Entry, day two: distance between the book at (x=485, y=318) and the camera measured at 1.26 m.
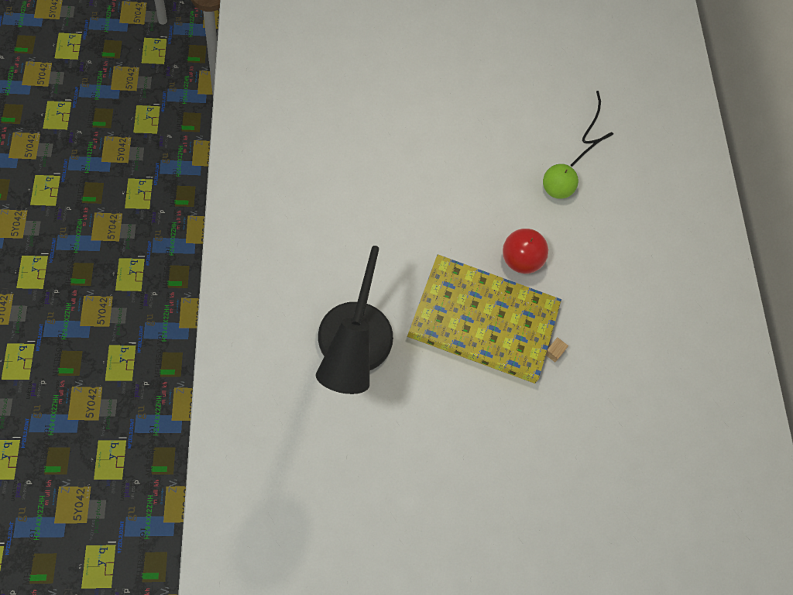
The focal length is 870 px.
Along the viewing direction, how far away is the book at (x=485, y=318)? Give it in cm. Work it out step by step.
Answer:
Depth: about 126.0 cm (as stated)
No estimate is needed, so the answer is 126.0 cm.
